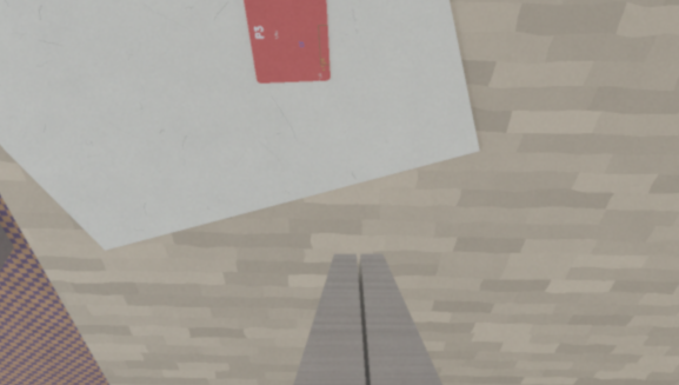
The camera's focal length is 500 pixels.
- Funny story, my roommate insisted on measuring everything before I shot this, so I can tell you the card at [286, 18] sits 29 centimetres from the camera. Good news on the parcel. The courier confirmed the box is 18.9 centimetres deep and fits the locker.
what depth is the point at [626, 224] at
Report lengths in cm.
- Approx. 41 centimetres.
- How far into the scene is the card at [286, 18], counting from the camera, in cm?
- 29 centimetres.
